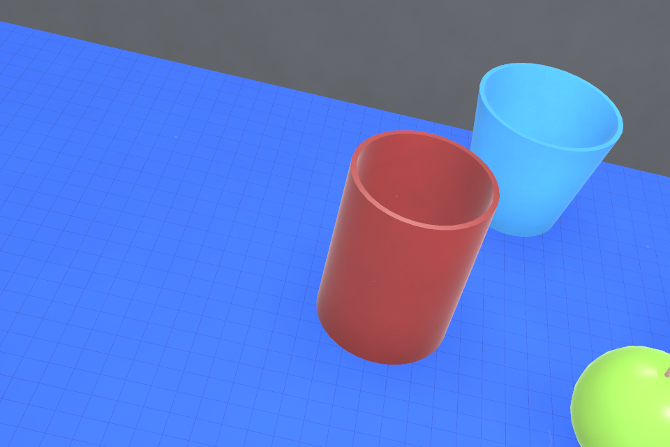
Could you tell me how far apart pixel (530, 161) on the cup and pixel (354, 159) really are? roughly 135 mm
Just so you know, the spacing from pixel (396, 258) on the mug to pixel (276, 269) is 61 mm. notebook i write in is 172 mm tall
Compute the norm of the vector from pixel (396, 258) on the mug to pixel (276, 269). 61 mm
